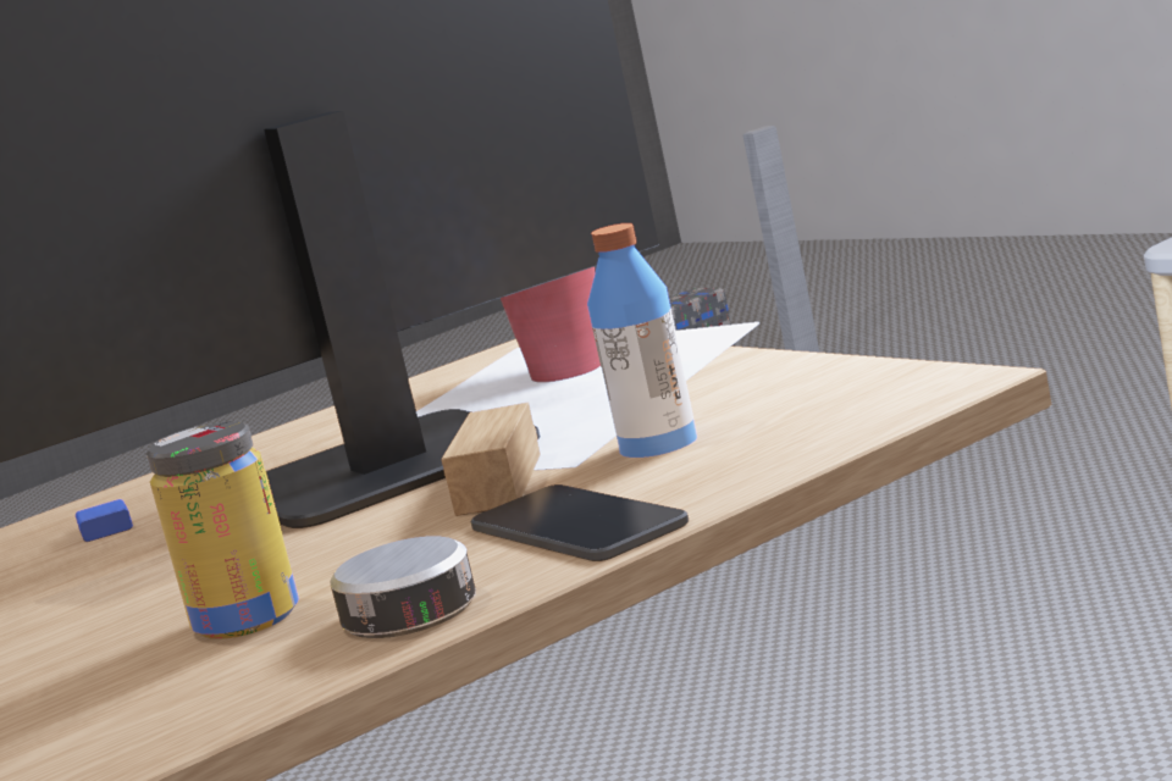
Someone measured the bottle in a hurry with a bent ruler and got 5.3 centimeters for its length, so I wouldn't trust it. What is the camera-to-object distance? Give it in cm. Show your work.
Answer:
Physical size ≈ 16.8 cm
Edges: (611, 225), (659, 454)
Size in pixels = √((659 - 611)² + (454 - 225)²) = 234 px
Focal length ≈ 2010 px
Distance from the camera = focal length × physical size / size in pixels = 2010 × 16.8 / 234 = 144.3 cm
